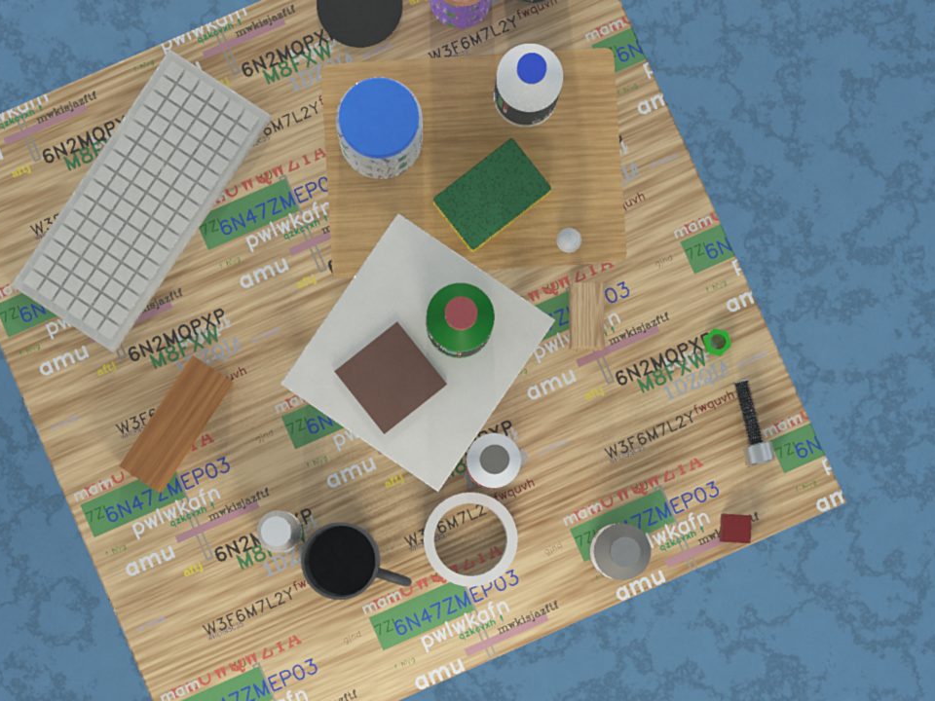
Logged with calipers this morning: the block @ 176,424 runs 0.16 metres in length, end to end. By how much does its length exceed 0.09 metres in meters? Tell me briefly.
That comes to 0.07 metres.

